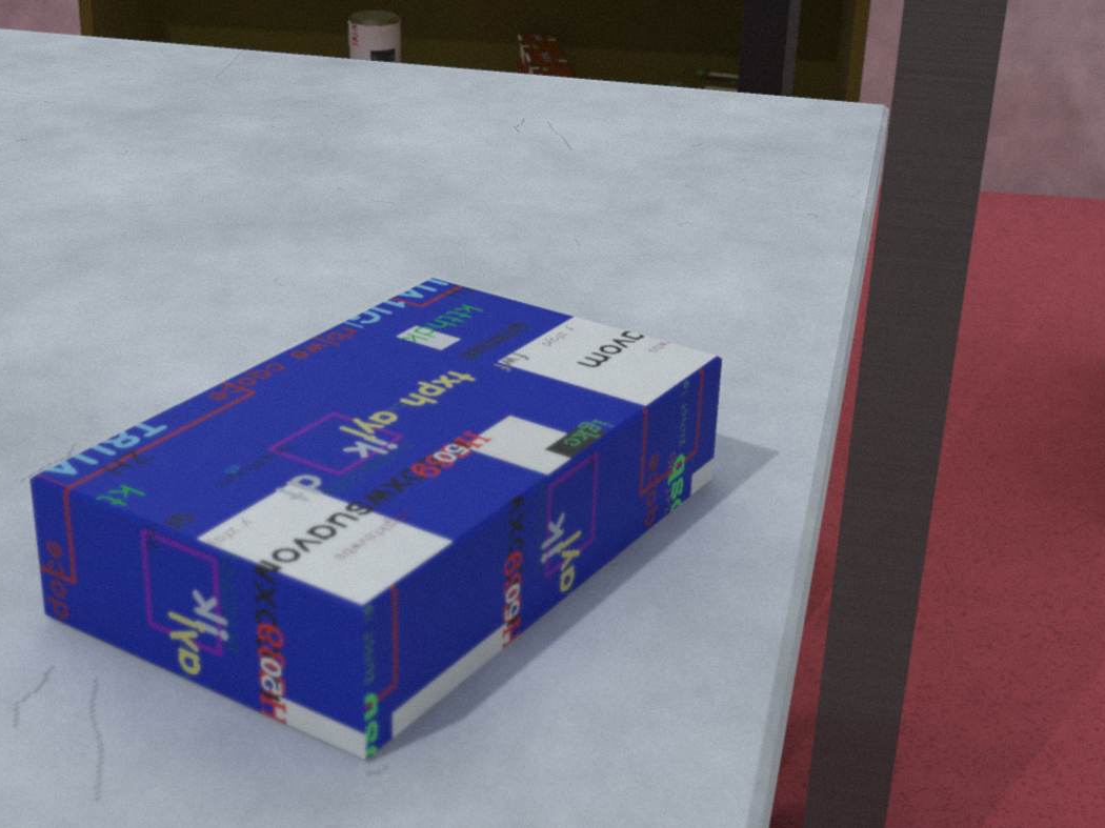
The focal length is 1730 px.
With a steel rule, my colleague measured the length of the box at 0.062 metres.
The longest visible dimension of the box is 0.062 metres.
